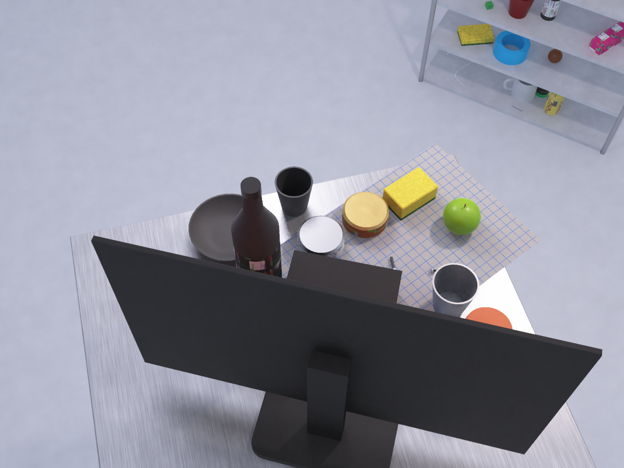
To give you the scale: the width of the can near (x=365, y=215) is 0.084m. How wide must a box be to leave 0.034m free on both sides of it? That would be 0.152m.
